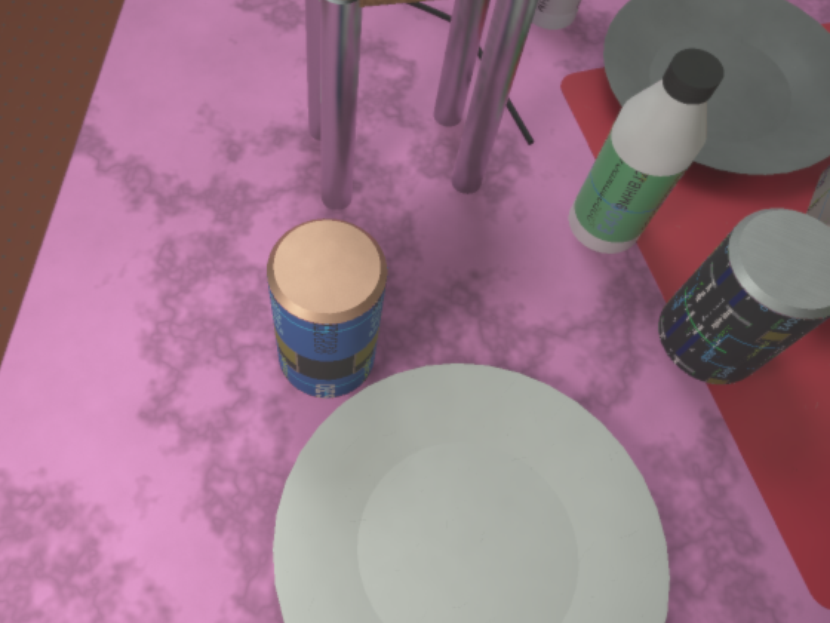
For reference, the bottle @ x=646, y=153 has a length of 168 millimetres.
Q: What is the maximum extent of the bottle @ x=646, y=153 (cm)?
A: 16.8 cm.
